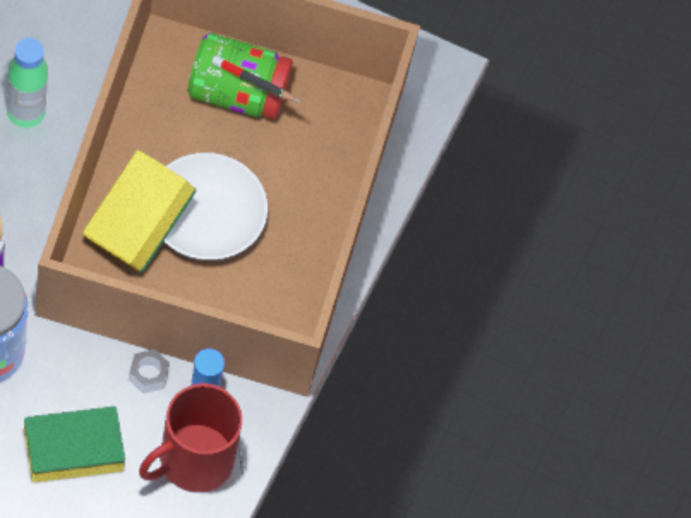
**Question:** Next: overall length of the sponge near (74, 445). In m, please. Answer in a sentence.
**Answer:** The span of the sponge near (74, 445) along its longest direction is 0.1 m.

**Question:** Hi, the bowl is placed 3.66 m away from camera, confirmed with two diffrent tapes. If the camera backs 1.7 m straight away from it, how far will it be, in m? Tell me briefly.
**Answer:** It works out to 5.36 m.

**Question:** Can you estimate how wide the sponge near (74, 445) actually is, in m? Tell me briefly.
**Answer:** The width of the sponge near (74, 445) is 0.07 m.

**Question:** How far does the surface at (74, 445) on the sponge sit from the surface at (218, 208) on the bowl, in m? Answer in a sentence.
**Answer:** Measured point to point, the surface at (218, 208) on the bowl and the surface at (74, 445) on the sponge are 0.33 m apart.

